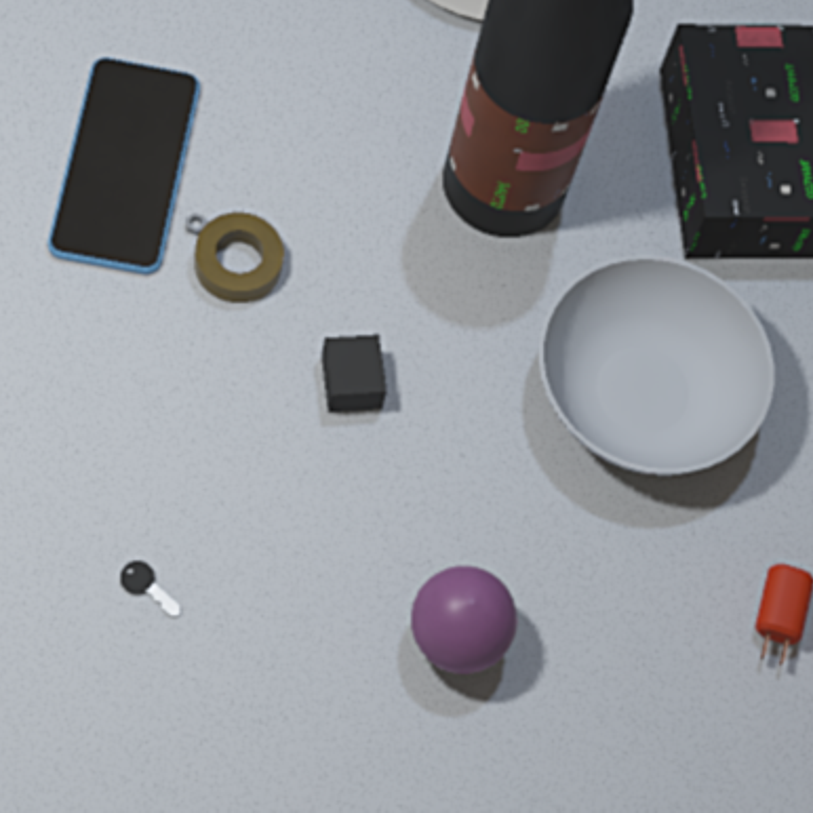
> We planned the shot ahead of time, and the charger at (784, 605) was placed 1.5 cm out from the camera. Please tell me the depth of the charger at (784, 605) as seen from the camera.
It looks closer to 1.49m, so I'd double-check that 1.5 cm.
